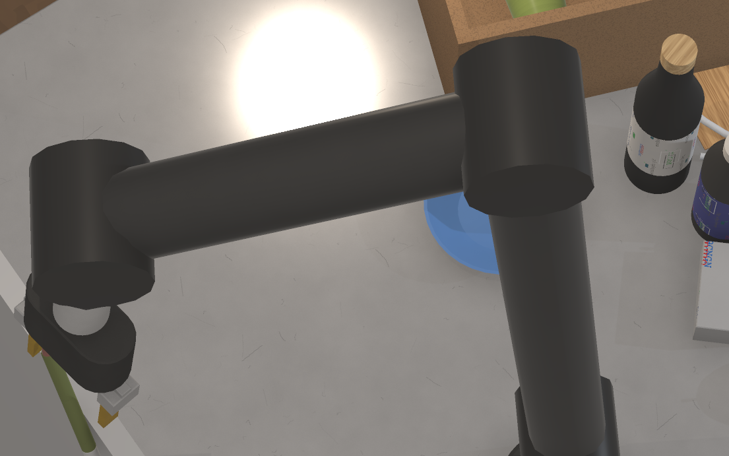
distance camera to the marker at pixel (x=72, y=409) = 2.23 metres
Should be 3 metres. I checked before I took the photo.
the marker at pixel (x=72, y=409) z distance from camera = 3 metres
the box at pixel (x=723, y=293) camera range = 3.47 metres
